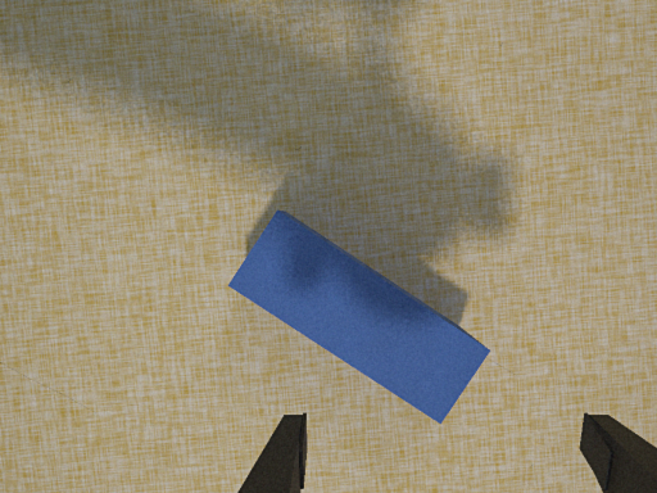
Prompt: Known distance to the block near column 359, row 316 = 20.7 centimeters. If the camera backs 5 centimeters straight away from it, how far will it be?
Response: 25.7 centimeters

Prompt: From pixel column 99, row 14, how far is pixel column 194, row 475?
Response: 20.1 centimeters

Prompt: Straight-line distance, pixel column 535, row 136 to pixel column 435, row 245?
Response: 6.3 centimeters

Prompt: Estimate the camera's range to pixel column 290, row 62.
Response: 24.8 centimeters

